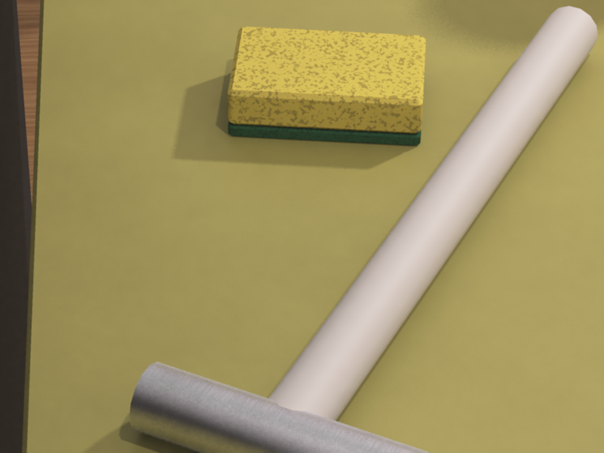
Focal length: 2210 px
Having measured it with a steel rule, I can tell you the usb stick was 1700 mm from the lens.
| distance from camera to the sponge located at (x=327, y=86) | 971 mm |
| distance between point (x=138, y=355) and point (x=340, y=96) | 168 mm |
